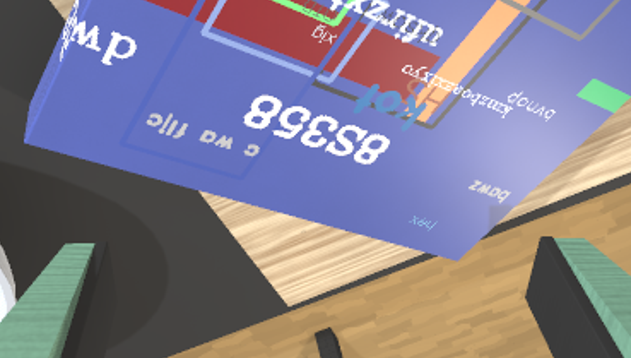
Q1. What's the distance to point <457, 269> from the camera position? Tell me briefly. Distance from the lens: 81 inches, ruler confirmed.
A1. 81 inches, as you mentioned.

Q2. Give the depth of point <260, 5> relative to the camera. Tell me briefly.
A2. The depth is 9.1 inches.

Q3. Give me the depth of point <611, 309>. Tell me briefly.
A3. Depth: 4.6 inches.

